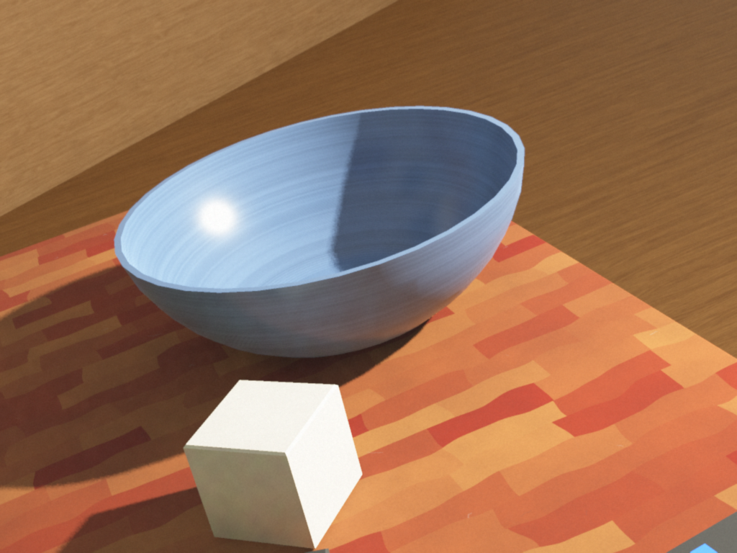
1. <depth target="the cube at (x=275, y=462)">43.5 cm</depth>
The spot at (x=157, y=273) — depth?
about 60 cm
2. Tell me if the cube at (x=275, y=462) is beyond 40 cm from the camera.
yes
